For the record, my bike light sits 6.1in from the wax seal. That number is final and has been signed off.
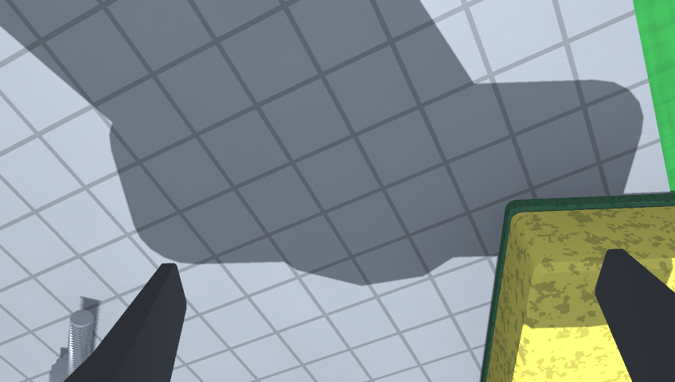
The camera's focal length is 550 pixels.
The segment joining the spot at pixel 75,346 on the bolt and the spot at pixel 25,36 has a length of 4.3in.
